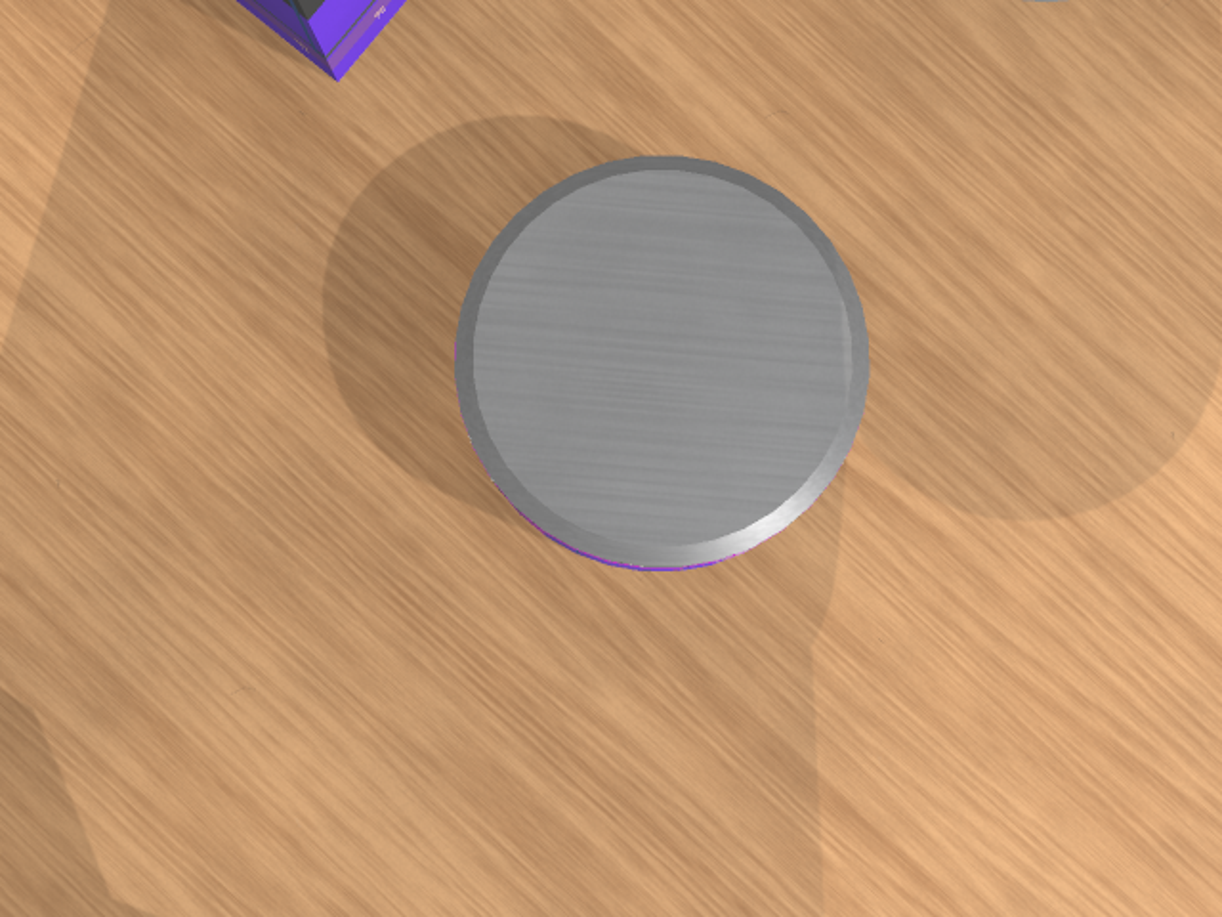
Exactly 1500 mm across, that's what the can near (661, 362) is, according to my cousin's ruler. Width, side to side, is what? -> It looks closer to 84 mm, so I'd double-check that 1500 mm.
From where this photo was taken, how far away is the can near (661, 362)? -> About 418 mm from the camera.
